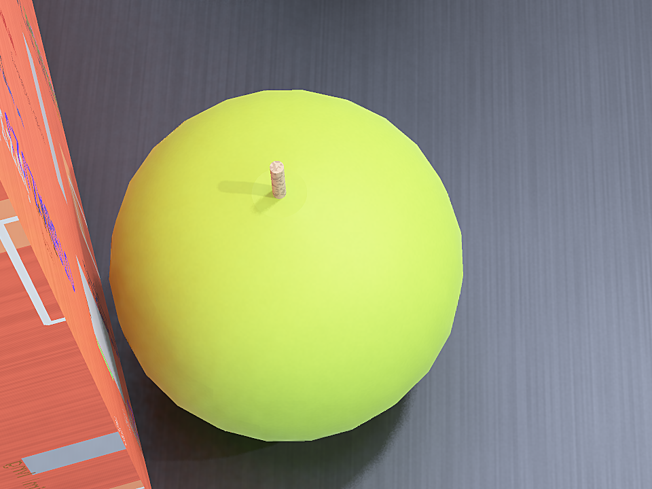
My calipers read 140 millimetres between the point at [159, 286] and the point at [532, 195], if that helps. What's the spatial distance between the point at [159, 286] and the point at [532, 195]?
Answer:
140 millimetres
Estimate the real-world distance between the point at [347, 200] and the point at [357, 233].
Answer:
roughly 9 millimetres
